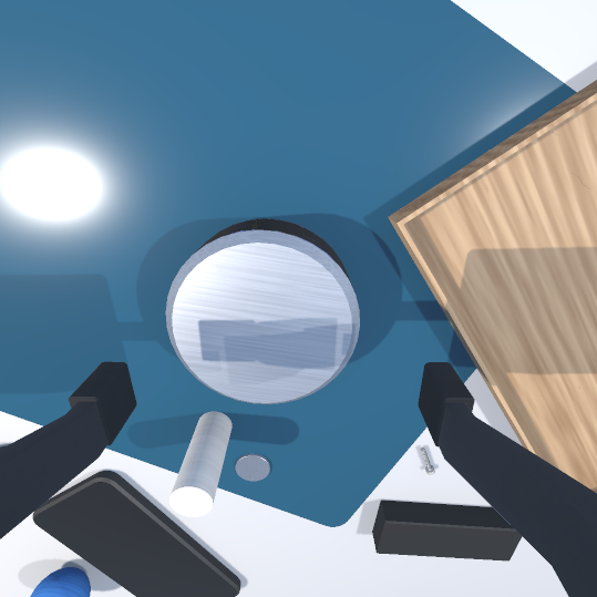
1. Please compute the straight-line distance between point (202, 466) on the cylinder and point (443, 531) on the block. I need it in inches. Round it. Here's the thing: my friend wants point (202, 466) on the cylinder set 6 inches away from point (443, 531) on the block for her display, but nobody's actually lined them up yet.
7 inches
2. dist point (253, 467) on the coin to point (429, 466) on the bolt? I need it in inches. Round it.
4 inches
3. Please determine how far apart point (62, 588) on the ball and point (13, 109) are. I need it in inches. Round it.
12 inches
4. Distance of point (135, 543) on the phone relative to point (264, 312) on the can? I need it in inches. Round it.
8 inches
